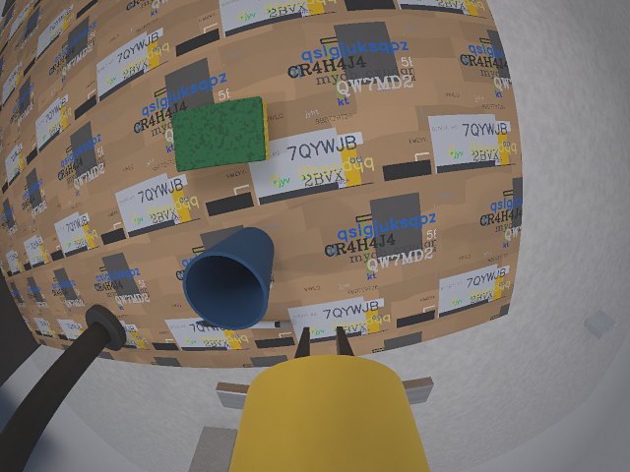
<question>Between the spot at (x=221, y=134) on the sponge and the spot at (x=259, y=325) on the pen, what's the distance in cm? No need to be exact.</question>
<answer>Approximately 22 cm</answer>
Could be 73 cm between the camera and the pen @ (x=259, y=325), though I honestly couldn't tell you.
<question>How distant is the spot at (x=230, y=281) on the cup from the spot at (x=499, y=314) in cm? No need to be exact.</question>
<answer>Approximately 38 cm</answer>
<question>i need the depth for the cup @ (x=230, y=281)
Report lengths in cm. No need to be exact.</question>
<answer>Approximately 24 cm</answer>
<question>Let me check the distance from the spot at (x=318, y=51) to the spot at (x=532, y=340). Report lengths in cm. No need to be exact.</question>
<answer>Approximately 208 cm</answer>
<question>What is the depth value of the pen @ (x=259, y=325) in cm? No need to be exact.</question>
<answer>Approximately 29 cm</answer>
